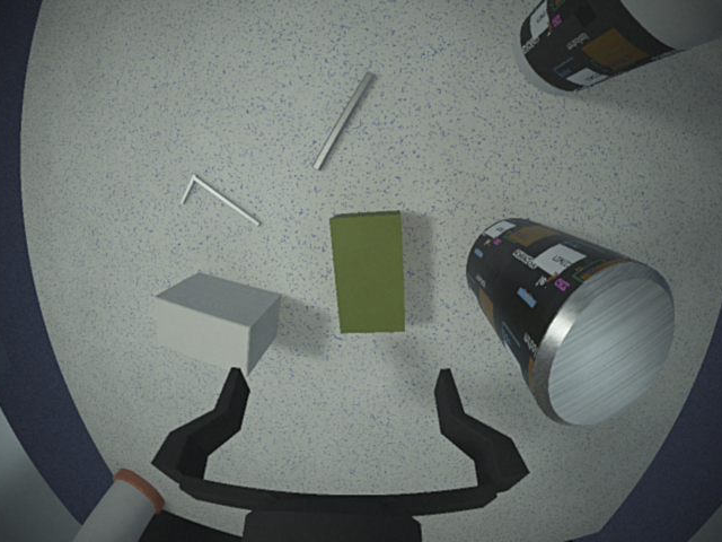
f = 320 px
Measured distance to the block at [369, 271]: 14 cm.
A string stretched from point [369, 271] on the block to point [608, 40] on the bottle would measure 13.1 cm.
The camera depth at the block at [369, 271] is 14 cm.
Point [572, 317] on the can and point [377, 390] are 13.7 cm apart.
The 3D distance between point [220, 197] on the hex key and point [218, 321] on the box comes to 6.7 cm.
